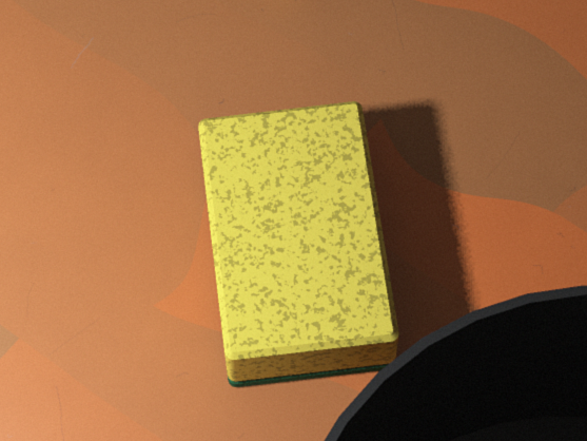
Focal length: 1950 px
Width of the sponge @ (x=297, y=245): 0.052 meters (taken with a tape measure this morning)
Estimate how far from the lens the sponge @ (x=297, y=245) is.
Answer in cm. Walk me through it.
Actual span = 5.2 cm (given)
Opposite edges: (213, 254), (381, 234)
Apparent span = √((381 - 213)² + (254 - 234)²) = 169 px
Depth = focal length · actual span / apparent span = 1950 · 5.2 / 169 = 60.0 cm
